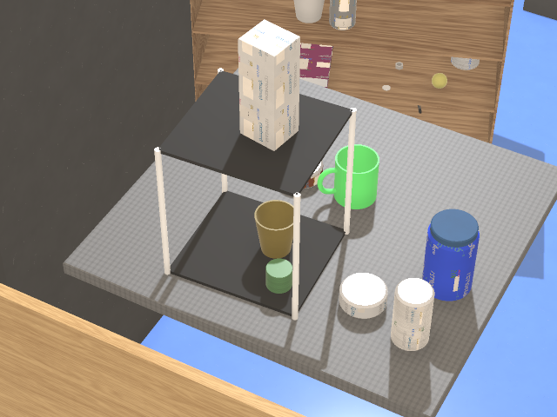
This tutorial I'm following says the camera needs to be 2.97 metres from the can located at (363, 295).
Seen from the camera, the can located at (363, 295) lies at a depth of 2.32 metres.
